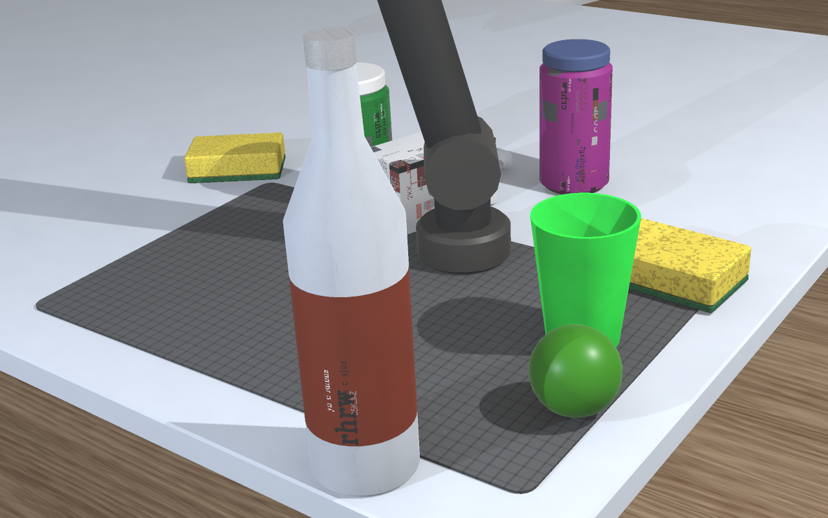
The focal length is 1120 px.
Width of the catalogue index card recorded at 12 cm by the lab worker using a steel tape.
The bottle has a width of 7.3 cm.
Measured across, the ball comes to 6.5 cm.
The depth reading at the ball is 77.3 cm.
